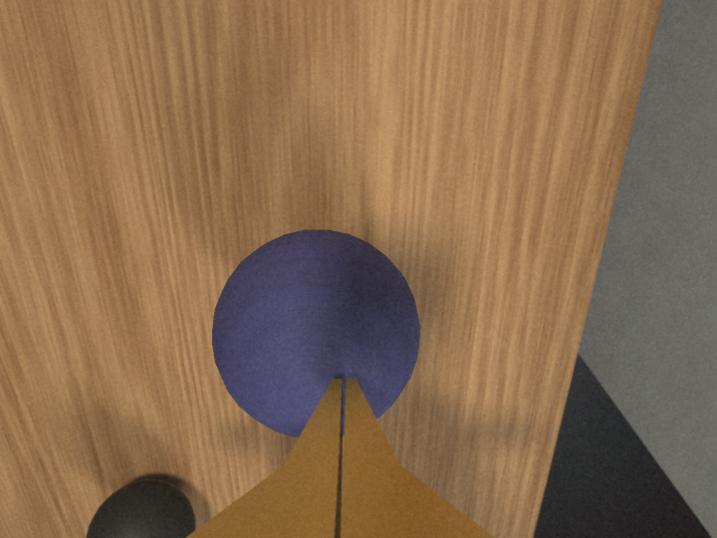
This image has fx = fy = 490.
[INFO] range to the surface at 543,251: 166 mm
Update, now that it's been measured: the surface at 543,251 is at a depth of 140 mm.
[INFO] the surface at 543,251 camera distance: 140 mm
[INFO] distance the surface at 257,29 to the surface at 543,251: 95 mm
